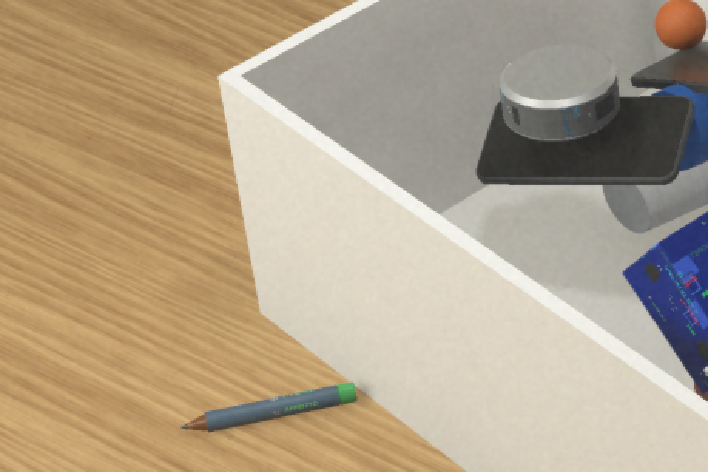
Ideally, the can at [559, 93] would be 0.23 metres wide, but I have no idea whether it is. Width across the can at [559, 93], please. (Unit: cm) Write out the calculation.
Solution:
Depth: about 218.8 cm
Endpoints: (502, 99), (617, 86)
Size in the image = sqrt((617 - 502)^2 + (99 - 86)^2) = 116 px
Focal length: about 3060 px
Physical size = depth * size in the image / focal length = 218.8 * 116 / 3060 = 8.3 cm
